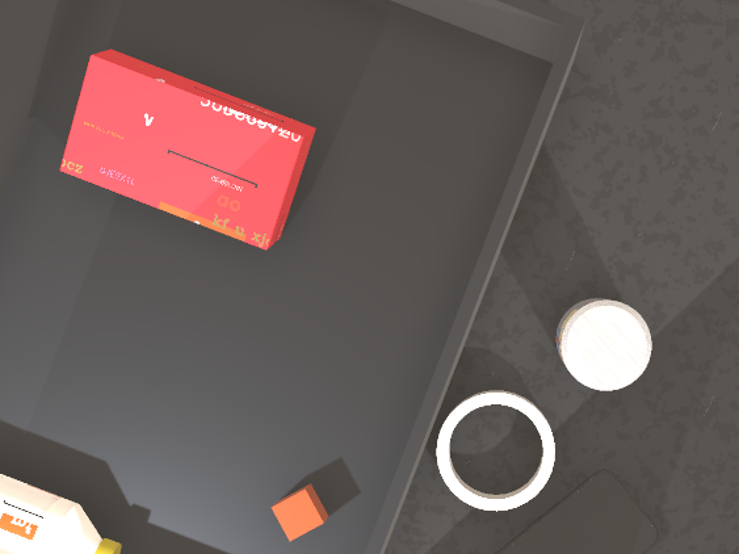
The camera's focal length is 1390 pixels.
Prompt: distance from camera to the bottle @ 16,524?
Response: 1.097 m.

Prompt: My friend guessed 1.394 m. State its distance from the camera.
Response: 1.097 m.

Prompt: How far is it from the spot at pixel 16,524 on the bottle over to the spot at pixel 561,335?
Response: 0.443 m.

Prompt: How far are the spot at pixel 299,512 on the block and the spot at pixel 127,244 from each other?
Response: 0.258 m.

